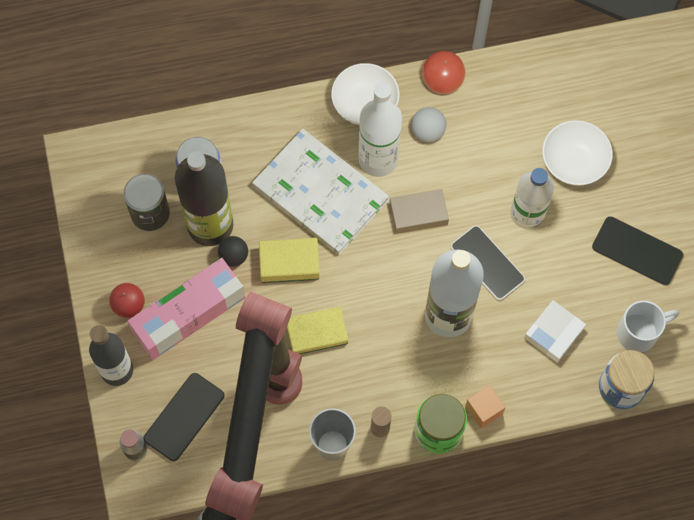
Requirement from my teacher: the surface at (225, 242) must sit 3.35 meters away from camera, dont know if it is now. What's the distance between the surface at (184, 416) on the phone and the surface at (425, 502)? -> Measured in 3D, the distance from the surface at (184, 416) on the phone to the surface at (425, 502) is 0.87 meters.
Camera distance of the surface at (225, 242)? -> In camera coordinates, the surface at (225, 242) has a depth of 2.87 meters.
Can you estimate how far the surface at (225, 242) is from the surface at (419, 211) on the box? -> The Euclidean distance from the surface at (419, 211) on the box to the surface at (225, 242) measures 0.36 meters.
